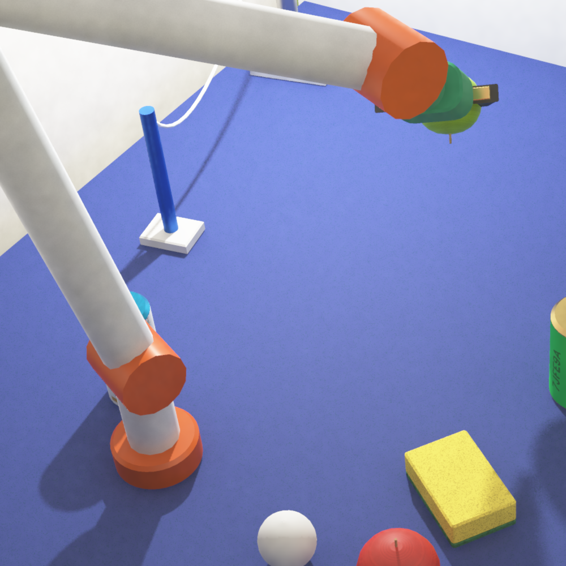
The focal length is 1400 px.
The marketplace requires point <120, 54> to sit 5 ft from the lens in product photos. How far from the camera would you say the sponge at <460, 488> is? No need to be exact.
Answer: approx. 4 ft
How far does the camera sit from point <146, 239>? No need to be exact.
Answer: approx. 6 ft
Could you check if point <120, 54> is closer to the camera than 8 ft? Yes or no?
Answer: yes
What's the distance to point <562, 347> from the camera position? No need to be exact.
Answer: approx. 5 ft
